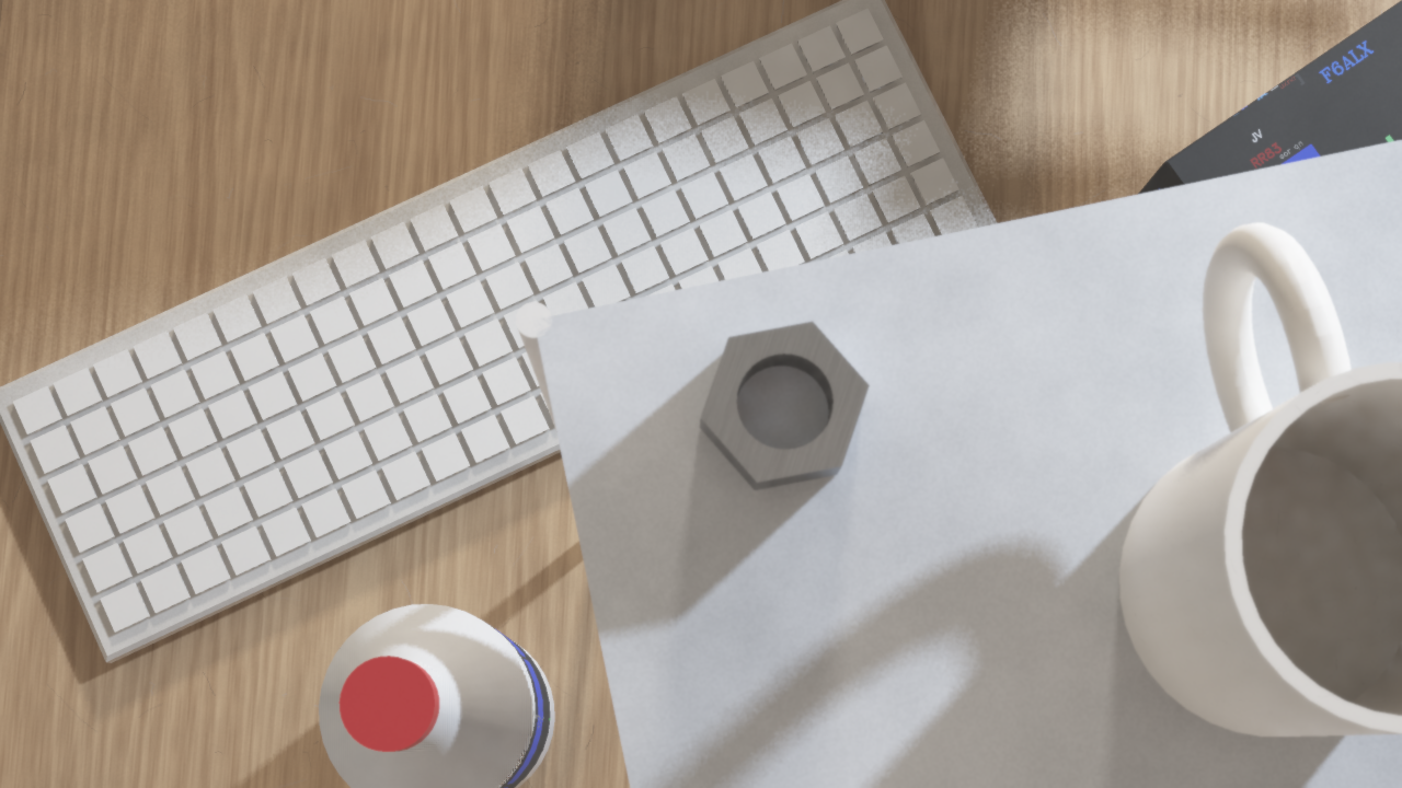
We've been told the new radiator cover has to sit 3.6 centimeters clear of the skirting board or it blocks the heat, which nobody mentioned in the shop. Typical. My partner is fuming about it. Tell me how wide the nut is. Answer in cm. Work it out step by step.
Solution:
Distance ≈ 52.5 cm
Edges: (713, 381), (853, 430)
Size in pixels = √((853 − 713)² + (430 − 381)²) = 148 px
Focal length ≈ 2450 px
Real size = distance × size in pixels / focal length = 52.5 × 148 / 2450 = 3.2 cm
